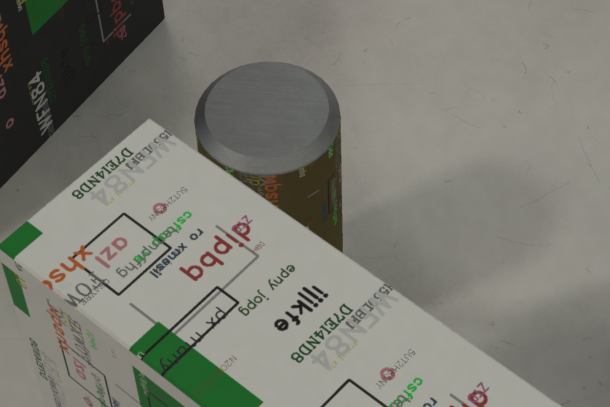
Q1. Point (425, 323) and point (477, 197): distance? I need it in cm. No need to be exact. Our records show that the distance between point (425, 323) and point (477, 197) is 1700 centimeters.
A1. 1700 centimeters can't be right. It looks like about 30 centimeters.

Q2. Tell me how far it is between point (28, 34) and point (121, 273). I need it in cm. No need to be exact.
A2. 28 centimeters

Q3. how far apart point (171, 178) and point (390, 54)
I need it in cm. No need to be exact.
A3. 33 centimeters

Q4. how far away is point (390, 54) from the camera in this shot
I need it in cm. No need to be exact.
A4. 80 centimeters

